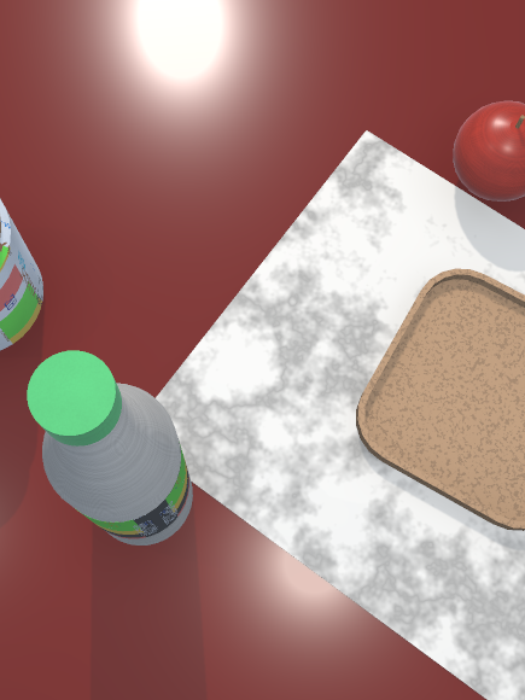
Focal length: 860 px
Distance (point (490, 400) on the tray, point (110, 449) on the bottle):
28.8 cm
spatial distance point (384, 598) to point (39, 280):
28.2 cm
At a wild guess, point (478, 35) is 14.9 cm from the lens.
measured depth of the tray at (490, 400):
53 cm
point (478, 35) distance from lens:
61.7 cm
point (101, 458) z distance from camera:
32.4 cm
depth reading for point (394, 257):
56.1 cm
